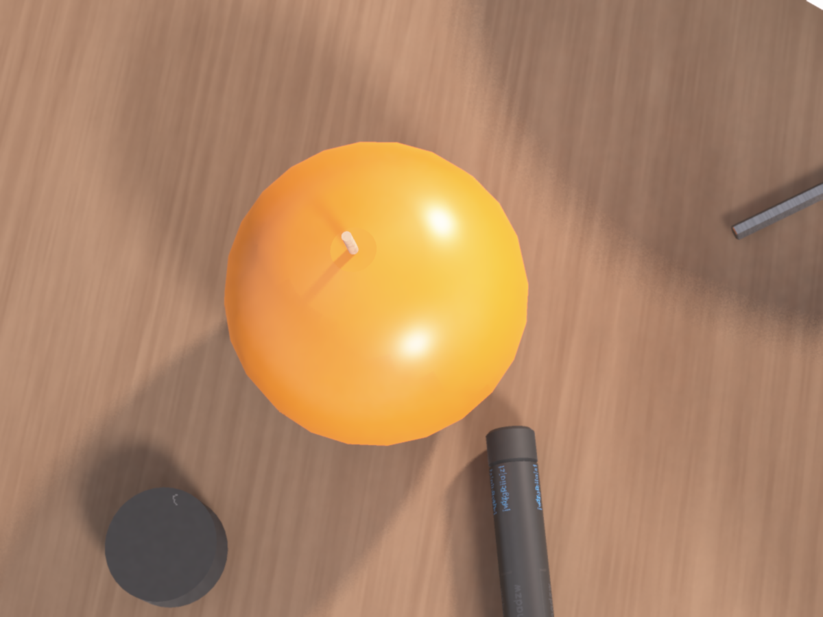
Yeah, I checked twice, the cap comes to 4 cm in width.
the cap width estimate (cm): 4
